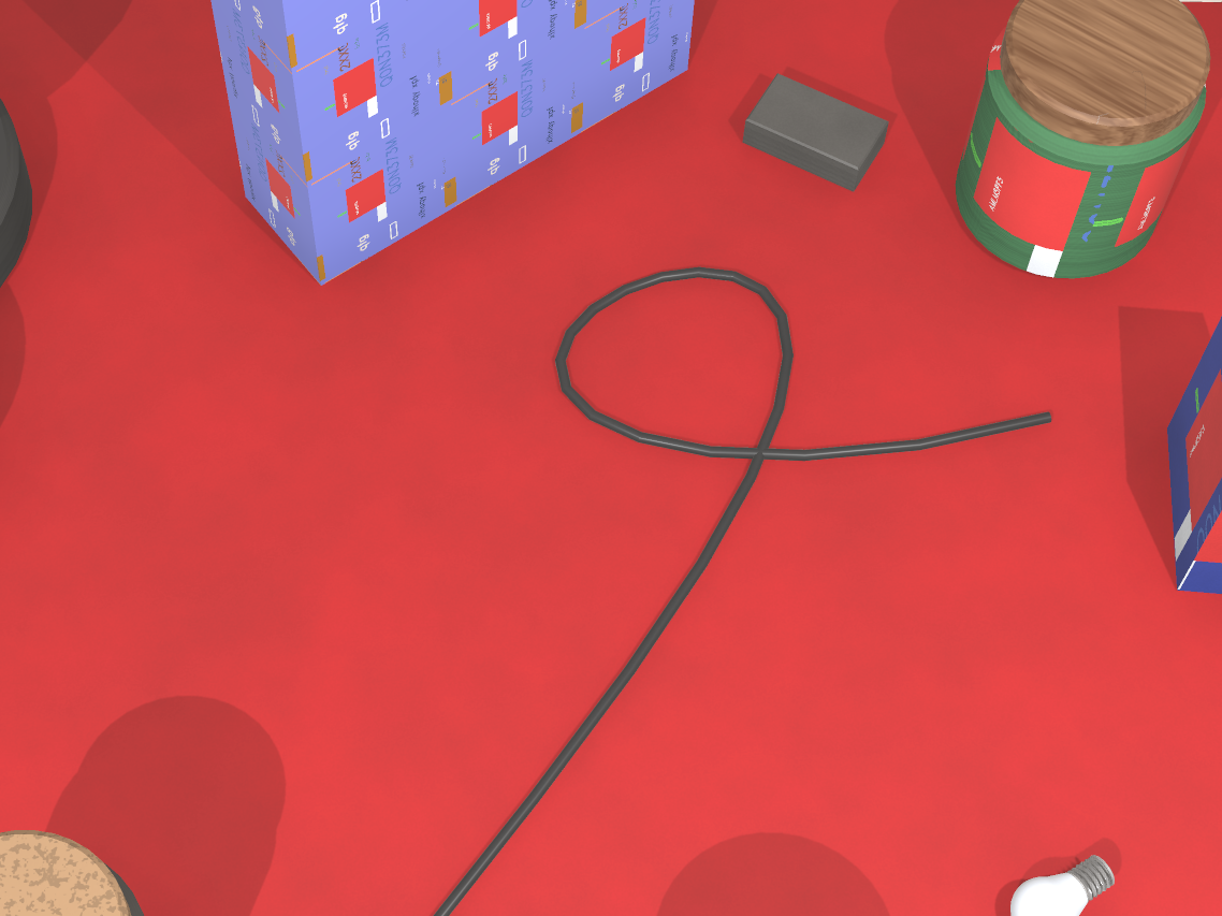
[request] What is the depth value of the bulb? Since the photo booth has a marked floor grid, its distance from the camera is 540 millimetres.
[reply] 540 millimetres
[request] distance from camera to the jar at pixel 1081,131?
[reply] ~593 millimetres
